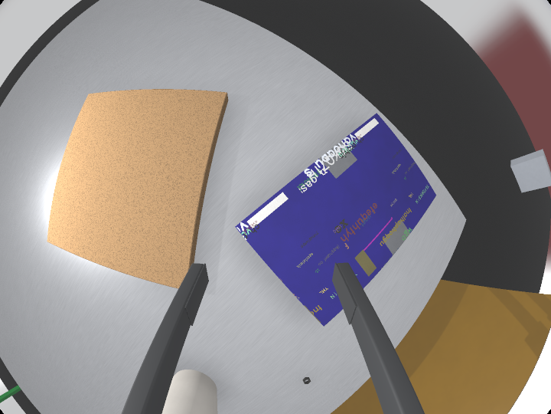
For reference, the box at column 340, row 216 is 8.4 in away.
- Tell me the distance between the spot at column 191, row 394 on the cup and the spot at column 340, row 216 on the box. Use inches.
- 10.1 in
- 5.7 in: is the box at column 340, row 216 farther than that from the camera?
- yep
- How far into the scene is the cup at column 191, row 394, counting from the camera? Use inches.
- 6.1 in
